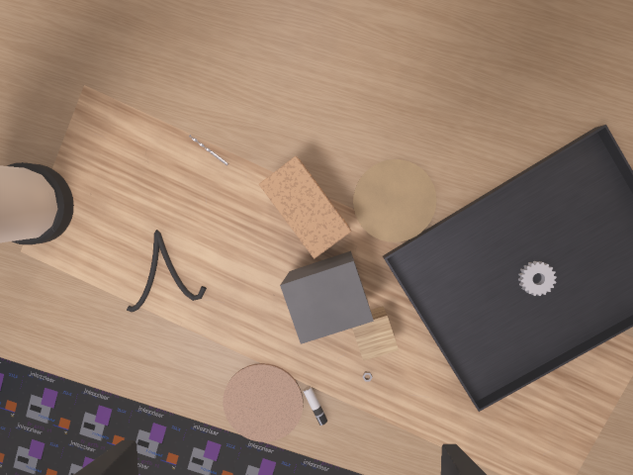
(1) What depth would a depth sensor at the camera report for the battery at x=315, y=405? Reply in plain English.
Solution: Somewhere near 470 mm.
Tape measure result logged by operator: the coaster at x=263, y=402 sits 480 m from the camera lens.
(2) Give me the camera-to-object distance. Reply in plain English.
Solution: It looks closer to 479 mm, so I'd double-check that 480 m.
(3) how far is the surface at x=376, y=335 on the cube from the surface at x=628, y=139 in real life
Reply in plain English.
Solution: Looks like 334 mm.
